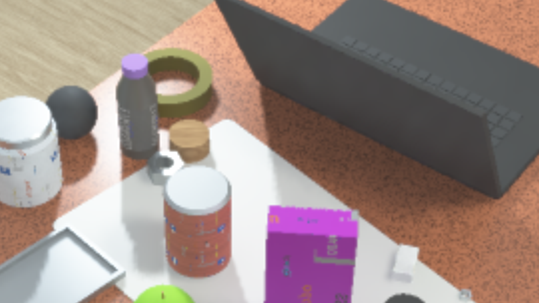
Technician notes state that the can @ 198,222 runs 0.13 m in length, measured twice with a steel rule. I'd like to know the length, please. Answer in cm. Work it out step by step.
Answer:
Actual span: about 13.0 cm (from the question)
Answer: 13.0 cm
